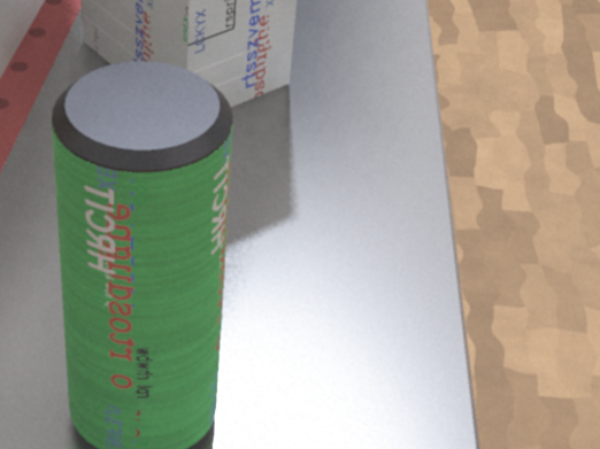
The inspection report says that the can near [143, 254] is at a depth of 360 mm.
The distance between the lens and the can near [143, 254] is 360 mm.
